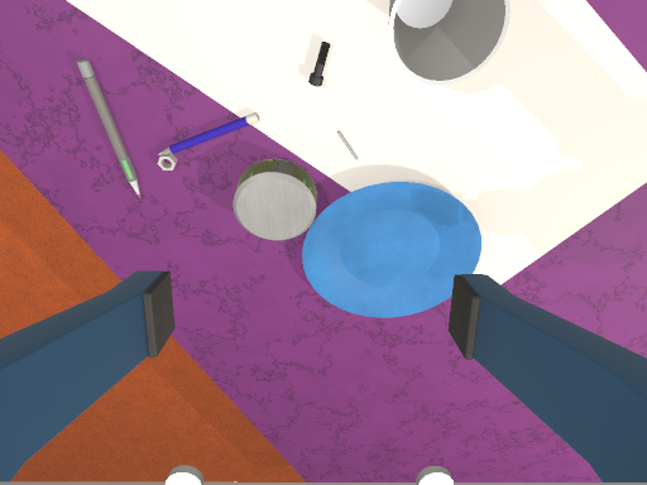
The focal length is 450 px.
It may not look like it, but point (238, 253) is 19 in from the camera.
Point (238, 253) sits 19 in from the camera.
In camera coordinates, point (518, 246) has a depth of 19 in.
